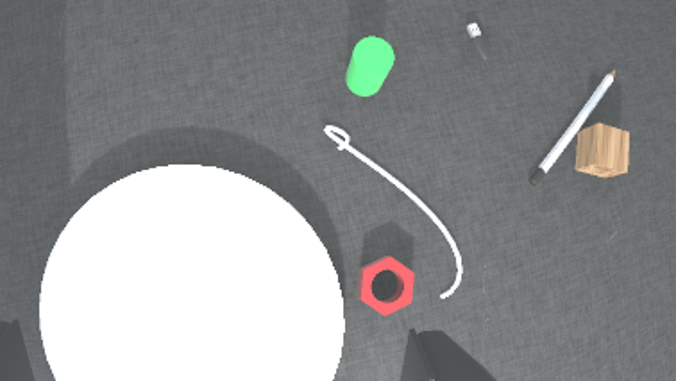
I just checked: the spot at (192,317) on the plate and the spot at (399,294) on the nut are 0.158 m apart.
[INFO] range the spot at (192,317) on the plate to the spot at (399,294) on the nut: 0.158 m
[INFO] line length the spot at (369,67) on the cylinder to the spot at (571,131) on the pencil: 0.194 m
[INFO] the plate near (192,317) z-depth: 0.371 m
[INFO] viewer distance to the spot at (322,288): 0.368 m
